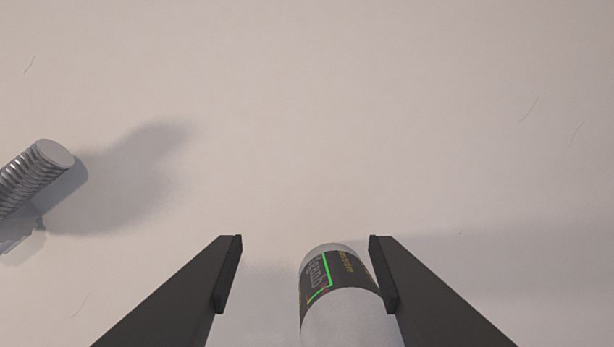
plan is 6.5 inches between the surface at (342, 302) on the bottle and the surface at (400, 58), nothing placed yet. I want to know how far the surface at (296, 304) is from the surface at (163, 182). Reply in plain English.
It comes to 4.5 inches.

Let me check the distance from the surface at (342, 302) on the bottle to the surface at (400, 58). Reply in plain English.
The distance is about 5.8 inches.

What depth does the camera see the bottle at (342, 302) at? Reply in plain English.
About 4.6 inches from the camera.

